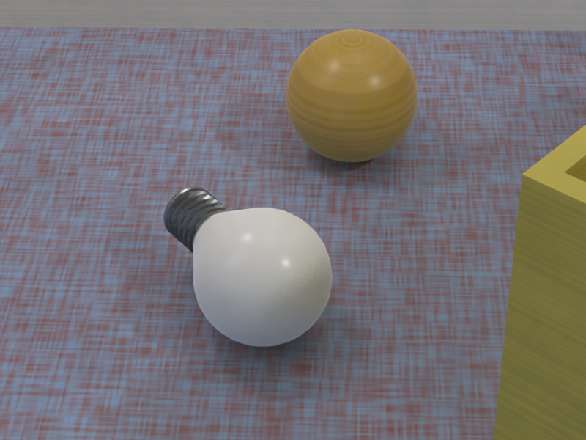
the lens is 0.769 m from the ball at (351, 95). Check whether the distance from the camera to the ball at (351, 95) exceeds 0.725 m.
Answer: yes
